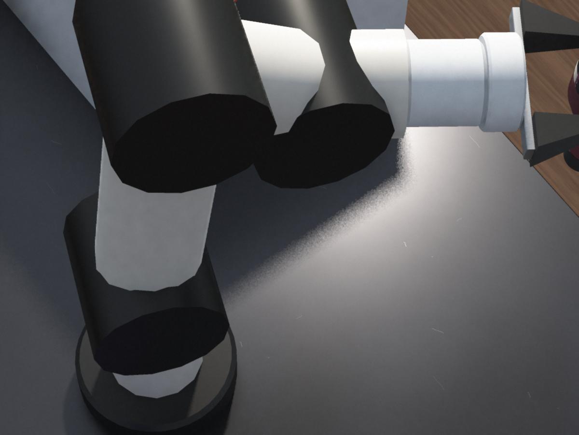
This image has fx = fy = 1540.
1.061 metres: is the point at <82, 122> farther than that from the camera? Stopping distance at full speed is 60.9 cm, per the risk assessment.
Yes.
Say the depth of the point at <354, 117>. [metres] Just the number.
1.03
